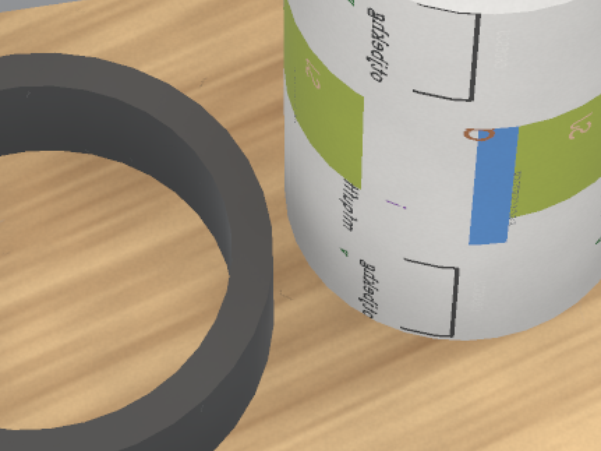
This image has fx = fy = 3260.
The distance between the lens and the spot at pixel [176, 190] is 65.8 centimetres.
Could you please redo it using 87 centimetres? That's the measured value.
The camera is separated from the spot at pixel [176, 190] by 87 centimetres.
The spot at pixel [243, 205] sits 83.2 centimetres from the camera.
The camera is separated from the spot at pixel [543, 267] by 81.6 centimetres.
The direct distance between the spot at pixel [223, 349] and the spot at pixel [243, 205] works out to 4.2 centimetres.
